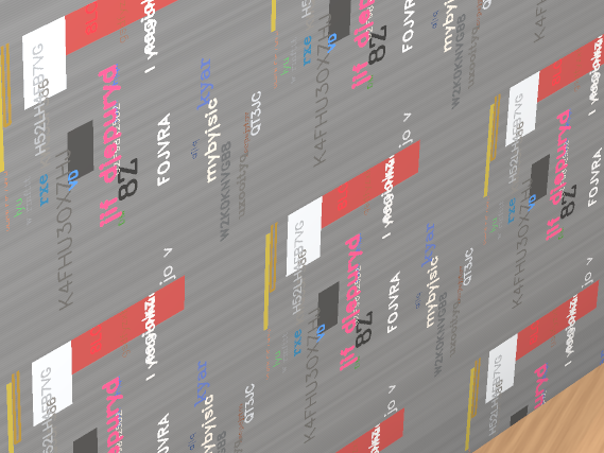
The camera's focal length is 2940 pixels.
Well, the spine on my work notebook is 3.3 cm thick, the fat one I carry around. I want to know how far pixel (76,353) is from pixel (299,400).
7.6 cm

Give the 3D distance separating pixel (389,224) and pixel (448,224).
2.2 cm

